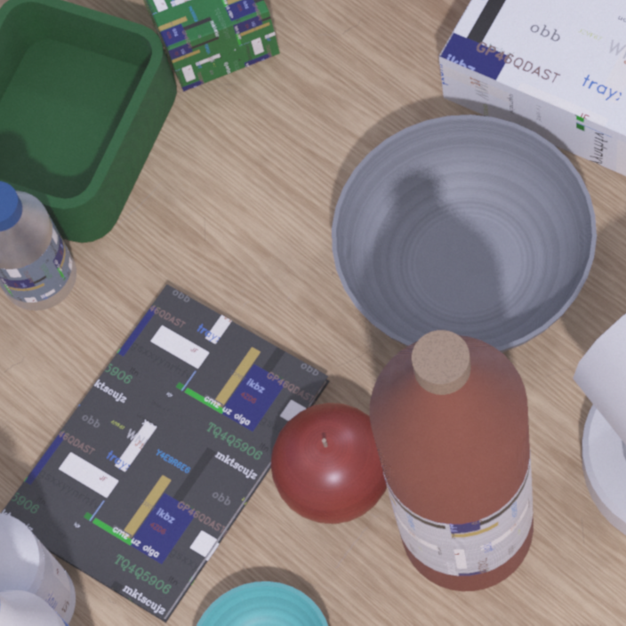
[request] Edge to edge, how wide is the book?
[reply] 0.135 m
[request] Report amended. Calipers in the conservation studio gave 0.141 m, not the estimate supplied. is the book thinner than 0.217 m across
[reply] yes
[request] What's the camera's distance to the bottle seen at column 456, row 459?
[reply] 1.128 m
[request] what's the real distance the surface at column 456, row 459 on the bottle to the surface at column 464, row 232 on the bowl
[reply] 0.363 m
